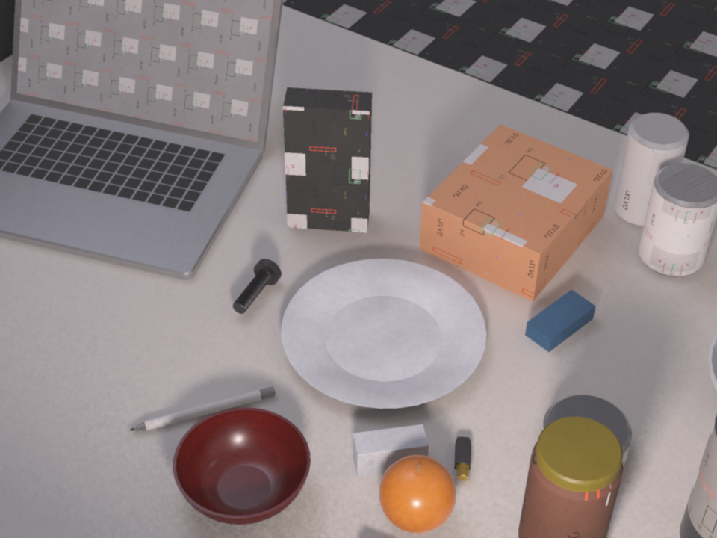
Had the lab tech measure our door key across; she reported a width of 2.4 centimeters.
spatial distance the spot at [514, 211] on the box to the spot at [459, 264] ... 8.9 centimeters
